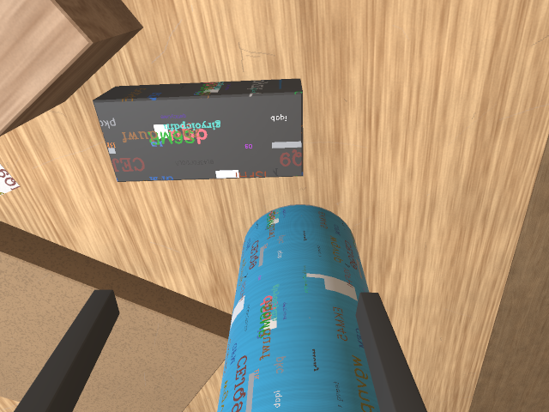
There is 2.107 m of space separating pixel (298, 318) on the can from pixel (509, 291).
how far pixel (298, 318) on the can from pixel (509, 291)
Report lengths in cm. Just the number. 210.7
